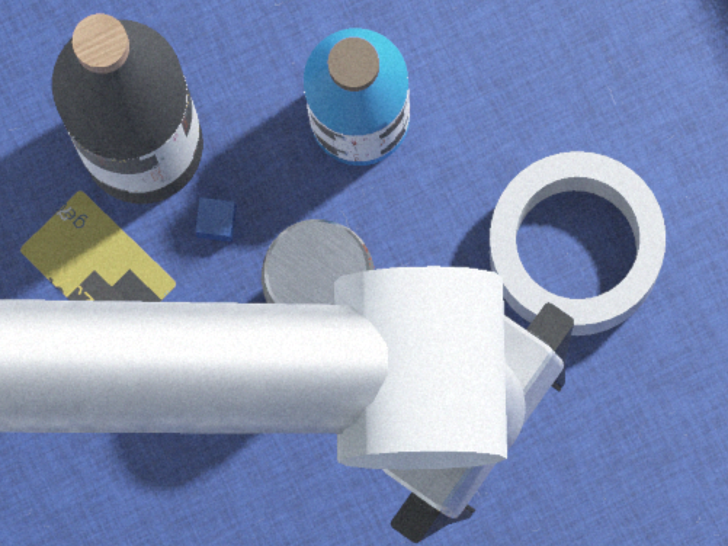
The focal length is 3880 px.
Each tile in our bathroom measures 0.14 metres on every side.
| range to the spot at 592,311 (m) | 2.35 |
